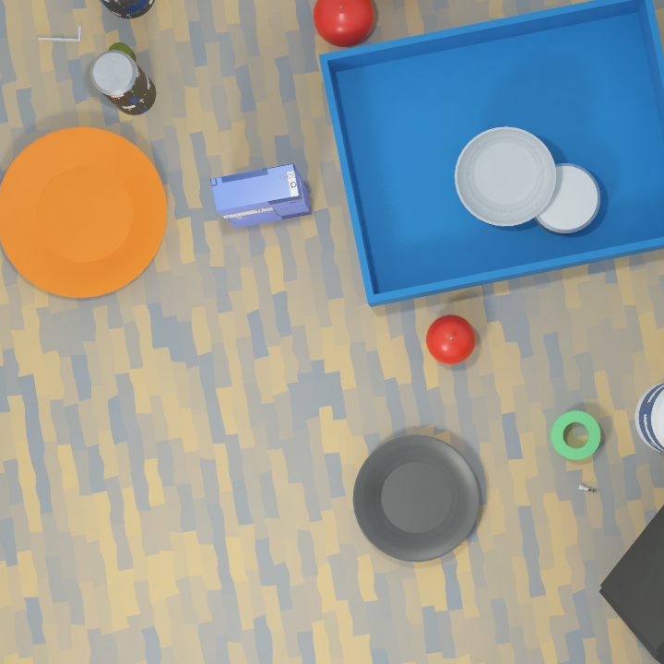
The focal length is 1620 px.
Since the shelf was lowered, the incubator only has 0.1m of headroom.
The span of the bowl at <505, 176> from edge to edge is 0.12m.
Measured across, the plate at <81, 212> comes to 0.21m.
